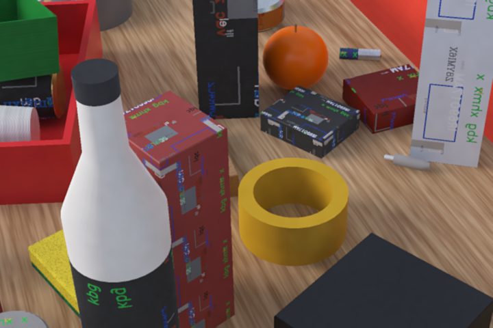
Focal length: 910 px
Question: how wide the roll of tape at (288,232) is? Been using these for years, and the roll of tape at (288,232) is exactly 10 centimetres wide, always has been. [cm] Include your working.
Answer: Physical size = 10.0 cm (given)
Answer: 10.0 cm
